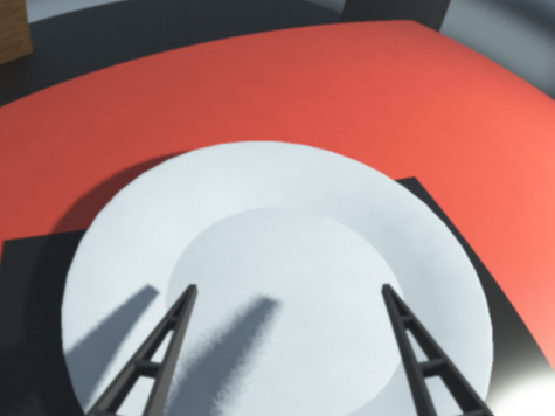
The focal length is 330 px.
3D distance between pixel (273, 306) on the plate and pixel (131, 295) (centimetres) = 8
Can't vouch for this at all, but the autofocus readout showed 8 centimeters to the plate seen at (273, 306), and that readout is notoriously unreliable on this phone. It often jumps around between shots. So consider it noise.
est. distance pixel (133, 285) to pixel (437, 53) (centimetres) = 80
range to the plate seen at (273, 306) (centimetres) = 18
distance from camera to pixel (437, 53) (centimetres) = 67
